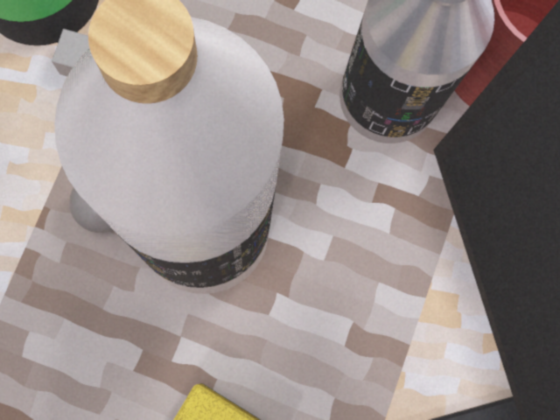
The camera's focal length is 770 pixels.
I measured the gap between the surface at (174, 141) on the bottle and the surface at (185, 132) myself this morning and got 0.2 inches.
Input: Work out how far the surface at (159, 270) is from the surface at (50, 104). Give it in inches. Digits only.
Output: 7.9
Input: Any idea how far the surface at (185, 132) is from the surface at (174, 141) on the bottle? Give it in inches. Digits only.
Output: 0.2
